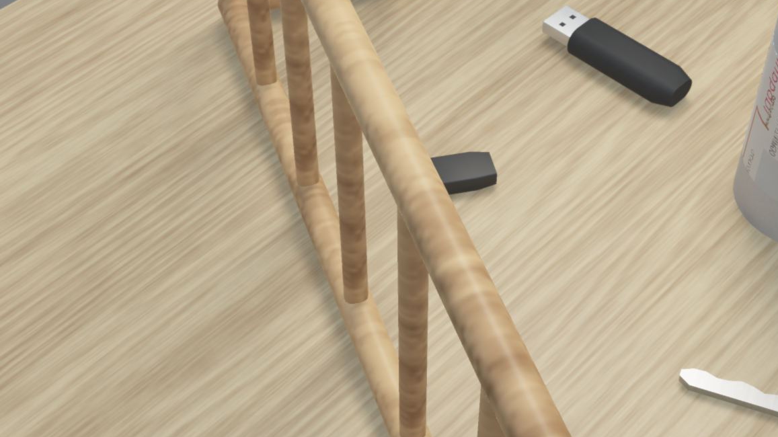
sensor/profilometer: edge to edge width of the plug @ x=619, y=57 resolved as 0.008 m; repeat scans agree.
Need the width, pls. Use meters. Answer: 0.008
